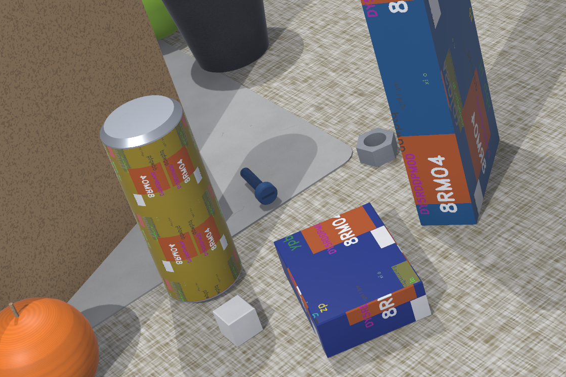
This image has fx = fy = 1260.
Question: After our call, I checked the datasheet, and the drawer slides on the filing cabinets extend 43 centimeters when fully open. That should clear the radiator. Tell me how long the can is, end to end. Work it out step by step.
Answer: Depth ≈ 79.8 cm
Edges: (131, 100), (216, 297)
Apparent span = √((216 - 131)² + (297 - 100)²) = 215 px
Real span = depth × apparent span / focal length = 79.8 × 215 / 1260 = 13.6 cm
